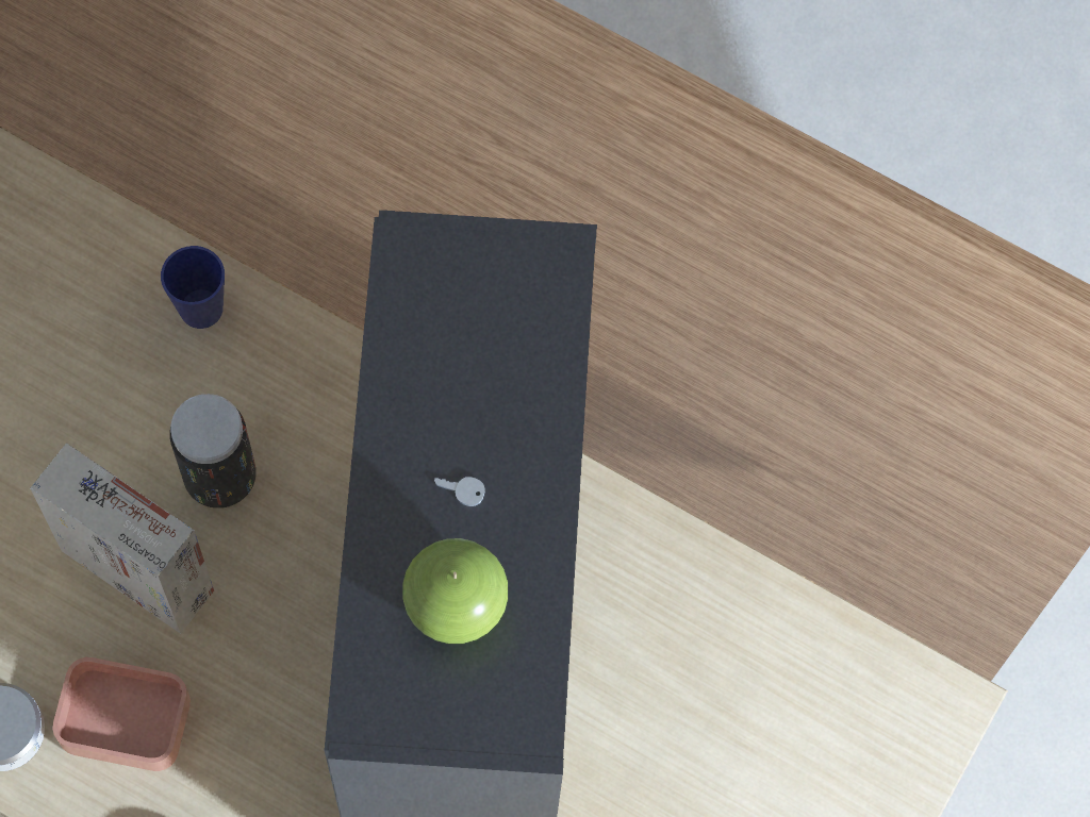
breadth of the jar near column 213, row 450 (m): 0.08
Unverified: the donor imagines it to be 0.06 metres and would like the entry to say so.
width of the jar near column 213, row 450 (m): 0.08
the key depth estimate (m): 2.12
